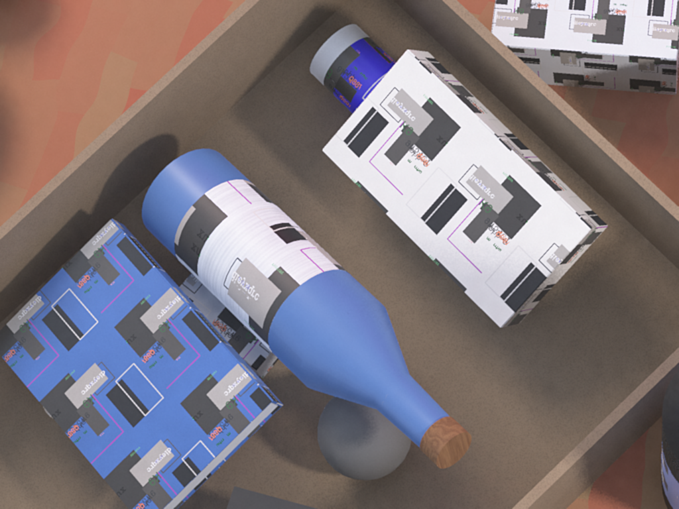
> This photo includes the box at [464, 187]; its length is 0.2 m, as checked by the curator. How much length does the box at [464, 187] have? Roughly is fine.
0.2 m
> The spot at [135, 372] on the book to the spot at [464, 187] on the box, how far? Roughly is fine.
roughly 0.3 m
